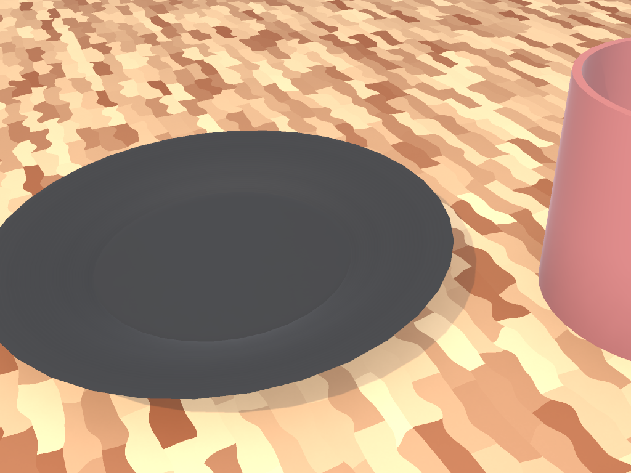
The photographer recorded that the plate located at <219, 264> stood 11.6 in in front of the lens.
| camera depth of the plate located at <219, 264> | 11.6 in |
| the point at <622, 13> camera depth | 22.1 in |
